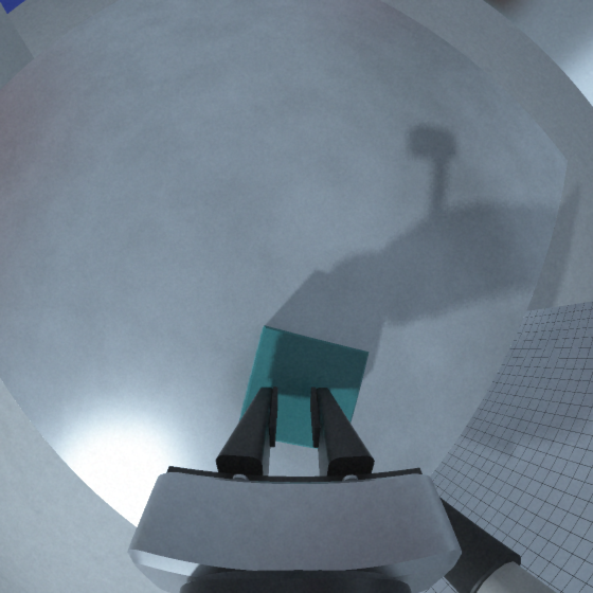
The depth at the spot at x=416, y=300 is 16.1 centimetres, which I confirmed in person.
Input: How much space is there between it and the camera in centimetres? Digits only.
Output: 16.1
